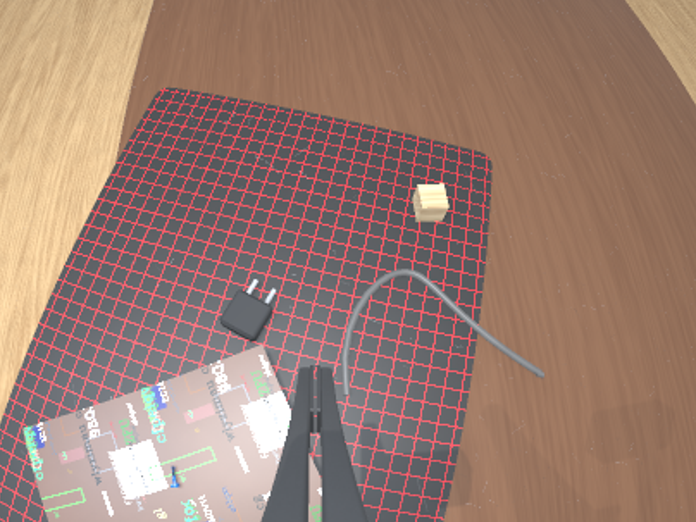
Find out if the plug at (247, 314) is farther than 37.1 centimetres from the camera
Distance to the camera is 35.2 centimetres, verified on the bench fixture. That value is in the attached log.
No
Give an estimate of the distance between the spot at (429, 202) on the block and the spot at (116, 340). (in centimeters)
28 centimetres
